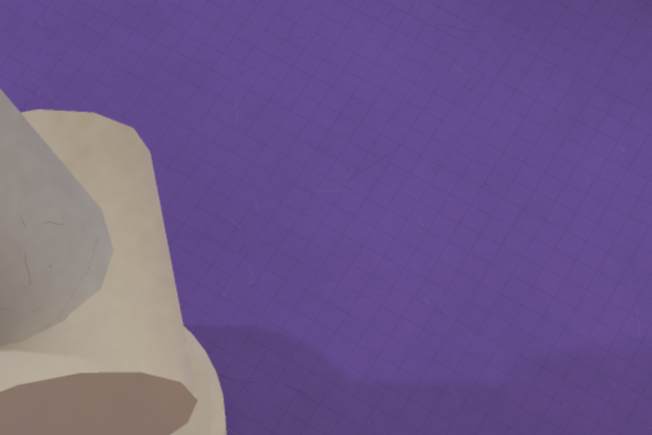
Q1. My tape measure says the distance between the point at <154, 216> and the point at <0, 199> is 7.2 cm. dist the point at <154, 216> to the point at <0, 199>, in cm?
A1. 7.2

